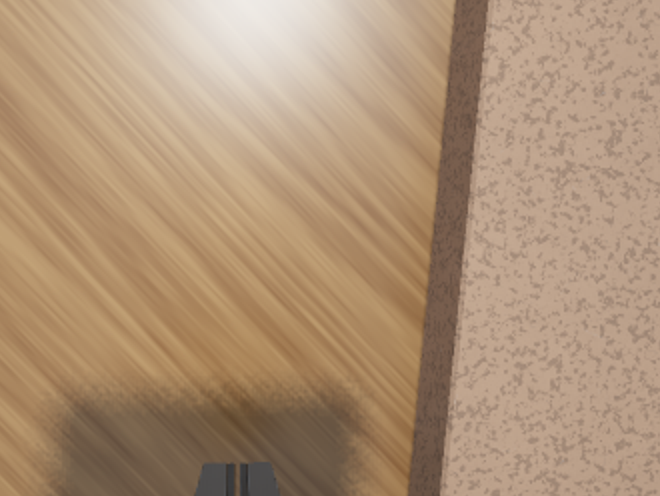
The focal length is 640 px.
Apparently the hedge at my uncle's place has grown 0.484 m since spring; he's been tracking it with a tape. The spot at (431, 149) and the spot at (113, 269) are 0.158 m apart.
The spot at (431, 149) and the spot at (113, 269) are 0.158 m apart.
